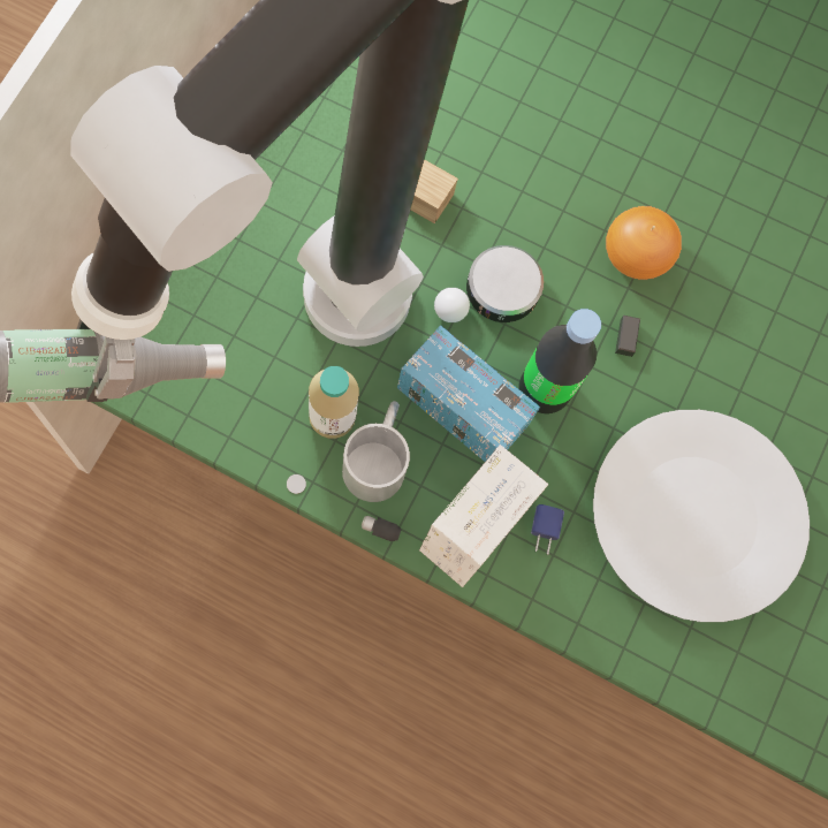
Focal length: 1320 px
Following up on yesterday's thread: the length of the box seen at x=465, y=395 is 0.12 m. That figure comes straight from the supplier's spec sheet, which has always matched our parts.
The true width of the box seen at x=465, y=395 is 0.07 m.
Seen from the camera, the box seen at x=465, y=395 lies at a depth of 1.22 m.
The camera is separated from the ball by 1.28 m.
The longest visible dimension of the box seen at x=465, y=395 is 0.12 m.
